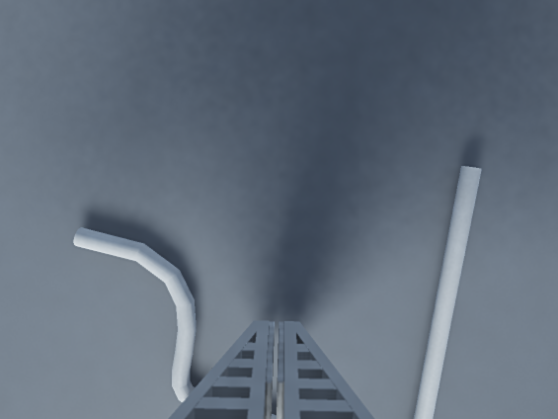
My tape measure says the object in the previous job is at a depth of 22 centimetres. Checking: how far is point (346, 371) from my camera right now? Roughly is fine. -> Roughly 11 centimetres.
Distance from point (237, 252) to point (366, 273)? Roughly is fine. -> Roughly 3 centimetres.
